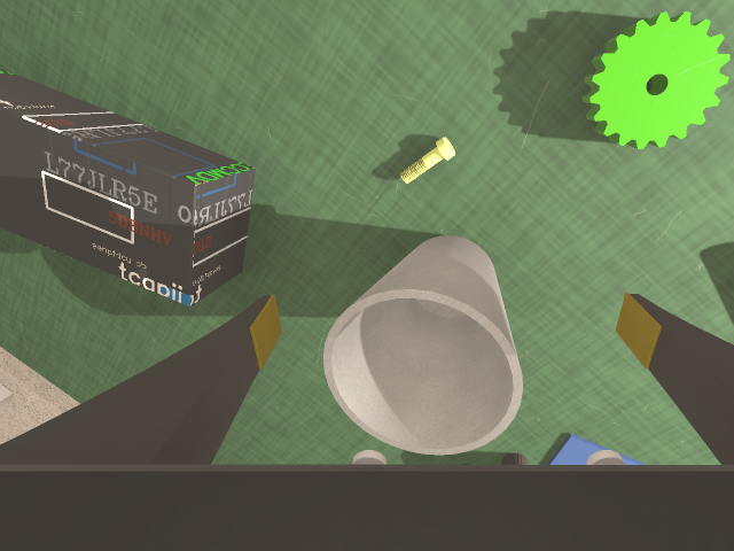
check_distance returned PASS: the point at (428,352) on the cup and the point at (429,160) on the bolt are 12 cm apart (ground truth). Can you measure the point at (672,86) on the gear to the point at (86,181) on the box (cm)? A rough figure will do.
About 32 cm.
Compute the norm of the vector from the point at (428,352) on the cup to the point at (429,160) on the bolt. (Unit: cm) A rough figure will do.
12 cm.
